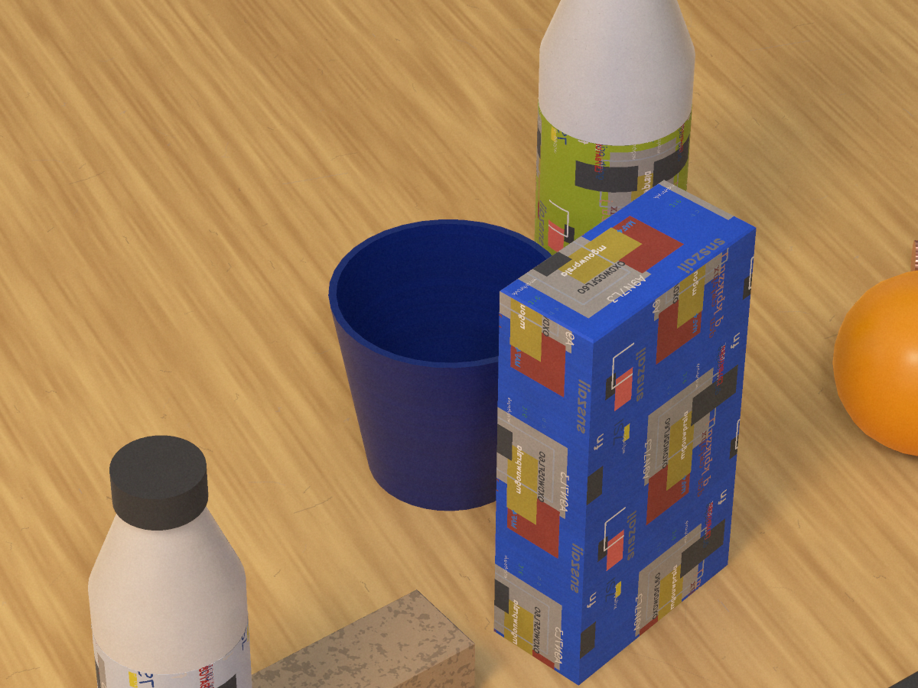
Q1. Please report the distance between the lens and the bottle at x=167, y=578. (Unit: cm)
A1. 92.6 cm.

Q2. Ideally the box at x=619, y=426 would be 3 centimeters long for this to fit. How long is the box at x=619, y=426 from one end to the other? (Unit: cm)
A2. 17.5 cm.

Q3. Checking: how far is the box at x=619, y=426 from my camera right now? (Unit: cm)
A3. 101.1 cm.

